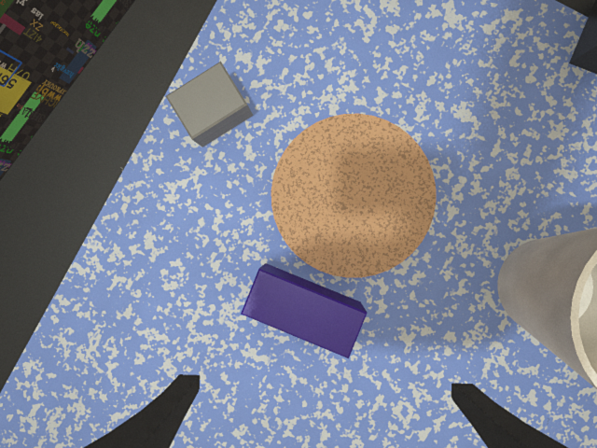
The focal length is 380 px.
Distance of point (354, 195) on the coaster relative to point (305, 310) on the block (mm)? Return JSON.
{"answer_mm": 74}

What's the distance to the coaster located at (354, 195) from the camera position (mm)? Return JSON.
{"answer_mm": 227}

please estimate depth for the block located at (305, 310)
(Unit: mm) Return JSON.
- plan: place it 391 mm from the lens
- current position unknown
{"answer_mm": 201}

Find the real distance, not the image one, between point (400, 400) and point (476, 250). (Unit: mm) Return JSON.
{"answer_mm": 101}

